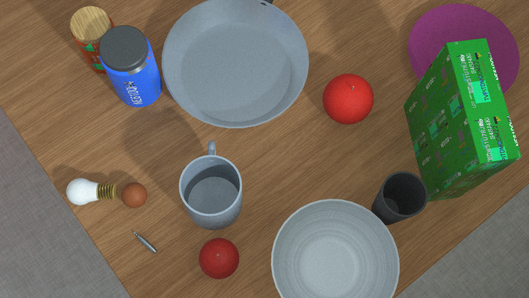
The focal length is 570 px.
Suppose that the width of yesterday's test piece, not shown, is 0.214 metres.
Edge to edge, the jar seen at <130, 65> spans 0.073 metres.
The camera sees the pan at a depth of 0.975 metres.
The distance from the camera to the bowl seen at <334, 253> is 0.88 metres.
